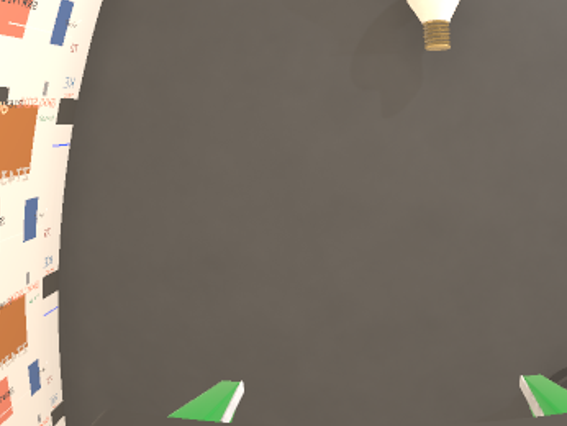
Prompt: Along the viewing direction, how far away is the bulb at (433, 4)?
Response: 36.1 cm

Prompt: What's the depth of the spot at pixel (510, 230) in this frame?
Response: 42.8 cm

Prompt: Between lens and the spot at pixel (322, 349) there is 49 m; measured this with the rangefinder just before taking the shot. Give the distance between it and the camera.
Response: It looks closer to 49.3 cm, so I'd double-check that 49 m.

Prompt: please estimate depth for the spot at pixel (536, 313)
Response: 43.8 cm

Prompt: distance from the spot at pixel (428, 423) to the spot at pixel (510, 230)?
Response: 26.2 cm

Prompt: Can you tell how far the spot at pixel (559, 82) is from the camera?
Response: 38.9 cm

